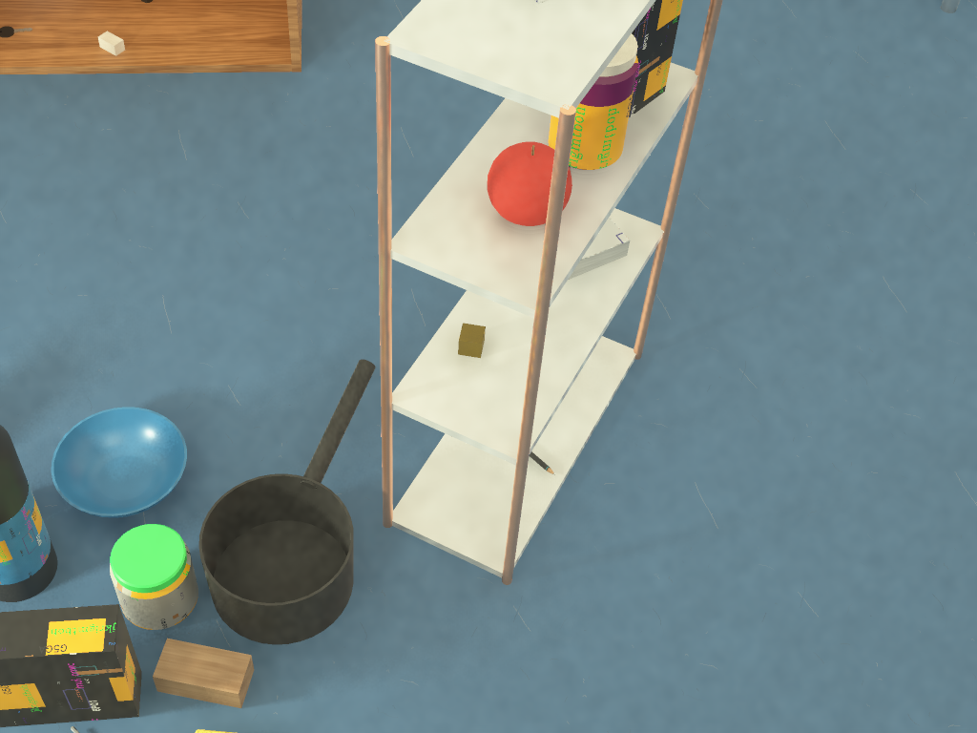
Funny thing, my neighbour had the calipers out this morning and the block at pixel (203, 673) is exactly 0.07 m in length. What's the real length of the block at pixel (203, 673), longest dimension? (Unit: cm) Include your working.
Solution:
Physical span = 7.0 cm (from the question)
There's nothing to calculate: the length is 7.0 cm.
